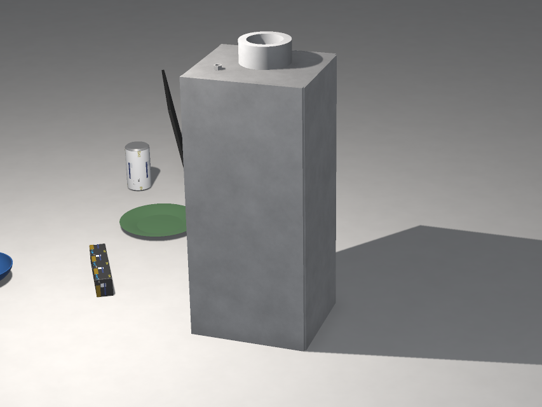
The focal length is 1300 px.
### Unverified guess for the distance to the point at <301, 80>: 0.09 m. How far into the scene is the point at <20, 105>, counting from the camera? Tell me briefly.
About 4.17 m from the camera.

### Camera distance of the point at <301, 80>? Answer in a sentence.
The point at <301, 80> sits about 2.53 m away.

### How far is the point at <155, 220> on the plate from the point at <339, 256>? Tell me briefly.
About 0.51 m, straight-line.

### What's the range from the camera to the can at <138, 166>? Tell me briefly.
Roughly 3.48 m.

